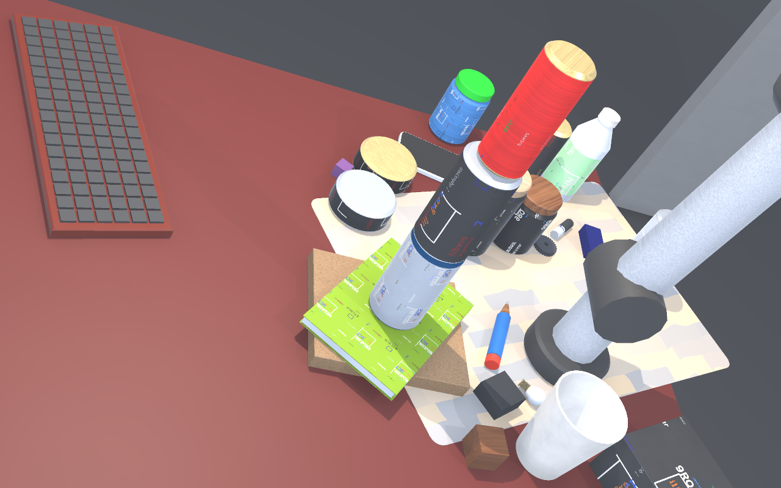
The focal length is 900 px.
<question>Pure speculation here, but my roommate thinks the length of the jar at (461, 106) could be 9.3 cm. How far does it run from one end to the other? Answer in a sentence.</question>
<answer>The span of the jar at (461, 106) along its longest direction is 11.3 cm.</answer>
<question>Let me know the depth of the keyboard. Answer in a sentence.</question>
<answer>The keyboard sits 104.7 cm from the camera.</answer>
